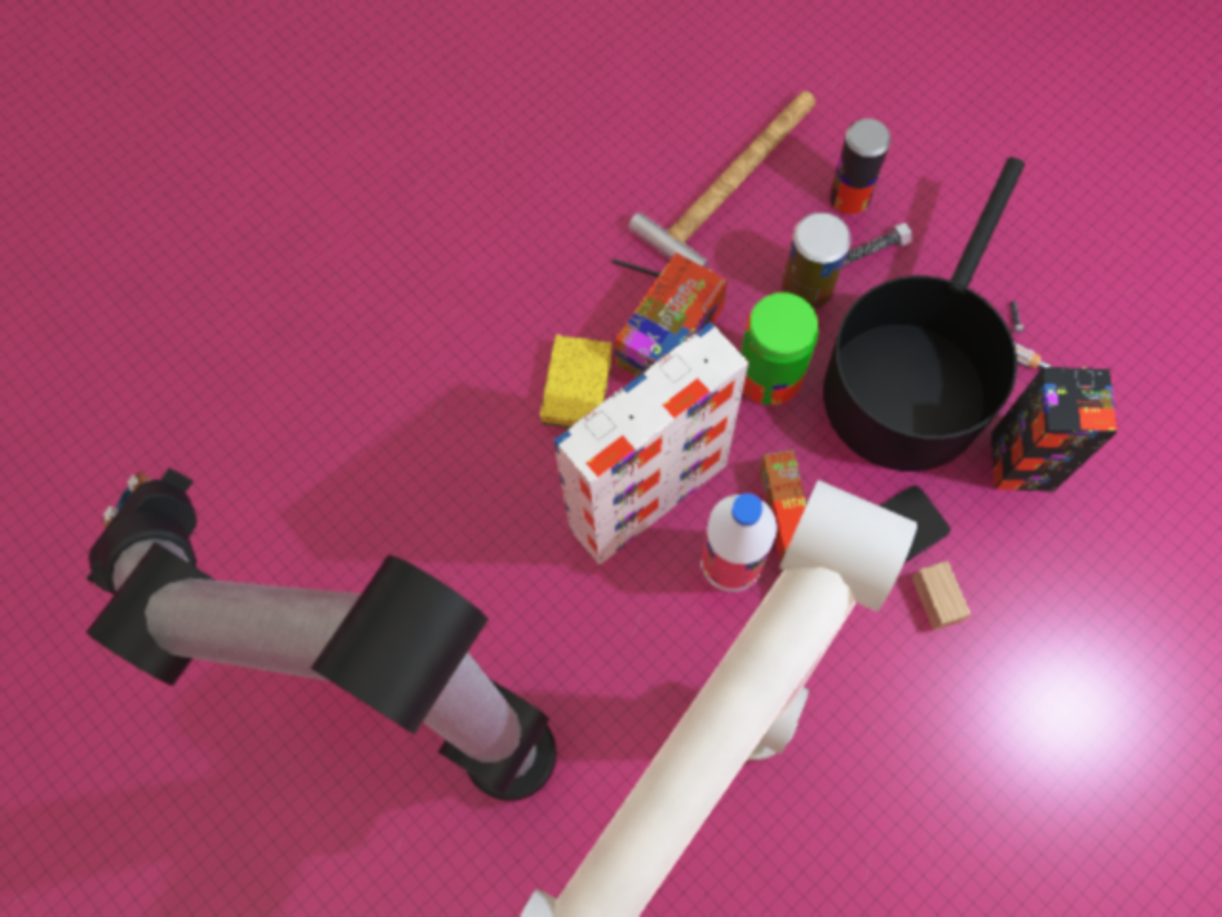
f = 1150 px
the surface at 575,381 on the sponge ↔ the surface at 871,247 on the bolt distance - 41 cm
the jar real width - 8 cm
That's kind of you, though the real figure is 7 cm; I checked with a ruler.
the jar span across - 7 cm
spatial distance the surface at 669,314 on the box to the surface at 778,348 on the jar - 15 cm
